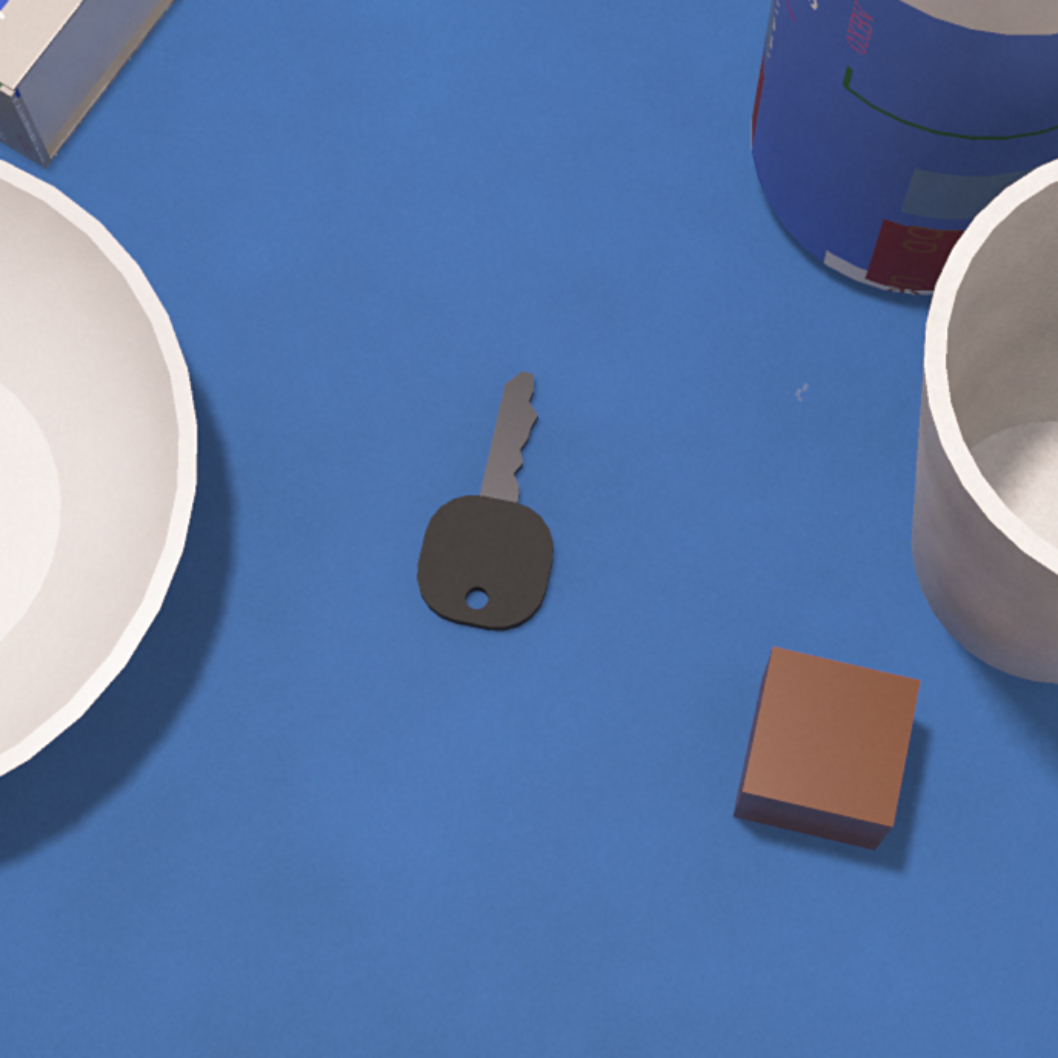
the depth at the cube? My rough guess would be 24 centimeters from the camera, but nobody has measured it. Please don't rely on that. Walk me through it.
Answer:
Physical span: about 2.5 cm
Edges: (751, 732), (903, 765)
Span in pixels = sqrt((903 - 751)^2 + (765 - 732)^2) = 156 px
Focal length: about 2490 px
Depth = focal length * physical span / span in pixels = 2490 * 2.5 / 156 = 39.9 cm
